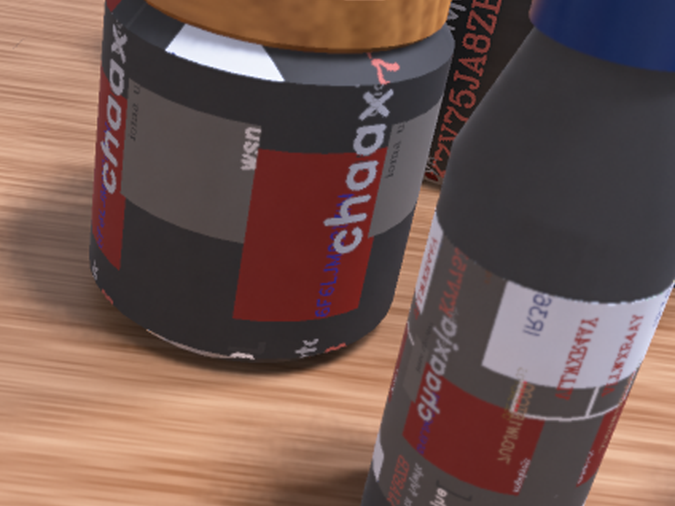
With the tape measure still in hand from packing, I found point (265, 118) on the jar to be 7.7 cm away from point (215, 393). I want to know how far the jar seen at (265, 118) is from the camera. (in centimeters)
Depth: 24.4 centimetres.
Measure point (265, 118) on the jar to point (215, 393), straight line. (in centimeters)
It's 7.7 centimetres, as stated.
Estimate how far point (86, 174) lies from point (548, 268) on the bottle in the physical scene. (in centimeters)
21.5 centimetres
